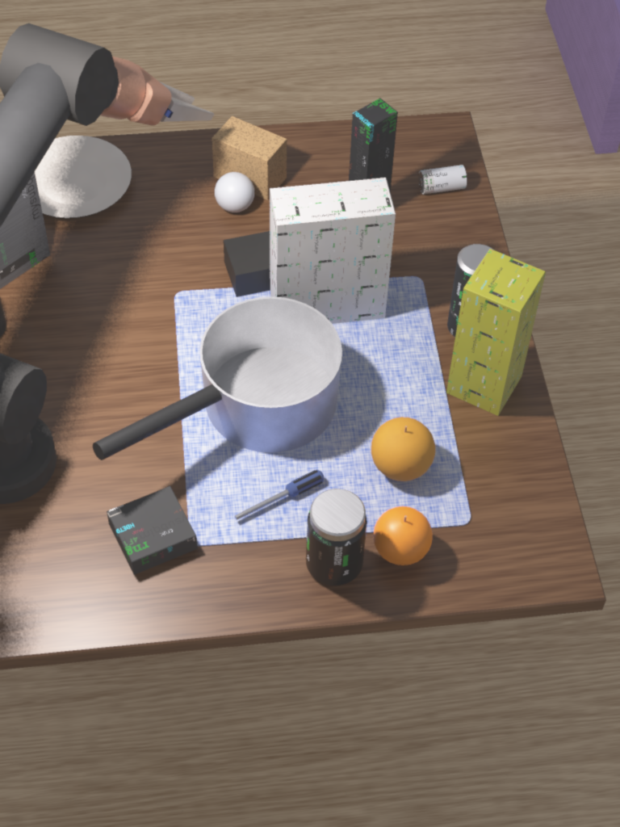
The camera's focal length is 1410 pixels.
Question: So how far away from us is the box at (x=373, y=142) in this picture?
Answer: Roughly 1.82 meters

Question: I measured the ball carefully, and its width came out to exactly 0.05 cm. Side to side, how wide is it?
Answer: It looks closer to 0.05 meters, so I'd double-check that 0.05 cm.

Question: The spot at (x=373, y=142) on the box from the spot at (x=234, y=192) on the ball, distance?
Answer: Roughly 0.21 meters

